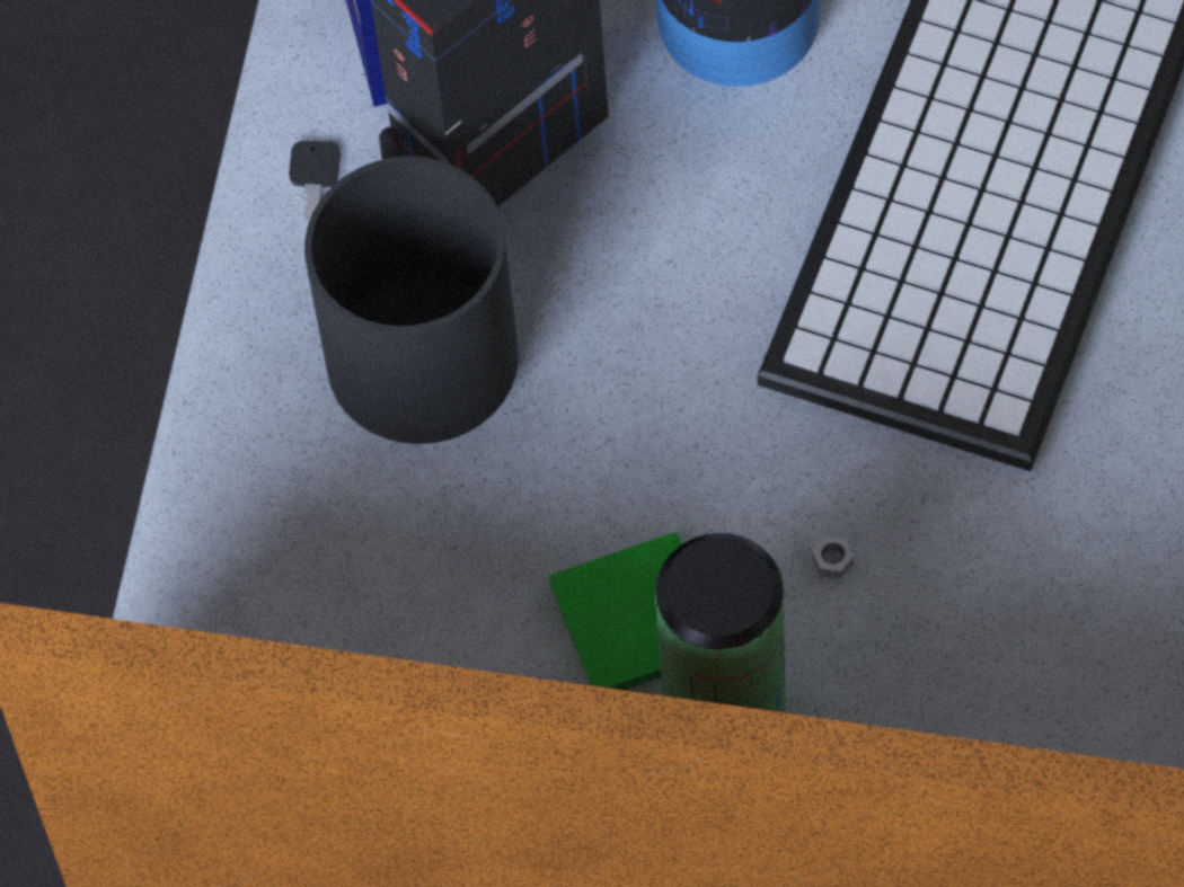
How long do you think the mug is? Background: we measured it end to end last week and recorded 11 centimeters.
11 centimeters
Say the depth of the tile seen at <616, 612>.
175 centimeters
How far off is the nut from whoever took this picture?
176 centimeters
